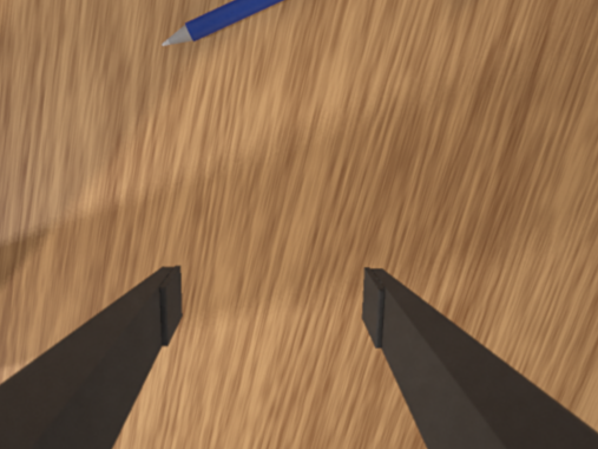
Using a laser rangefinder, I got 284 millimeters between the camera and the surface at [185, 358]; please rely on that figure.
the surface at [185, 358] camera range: 284 millimeters
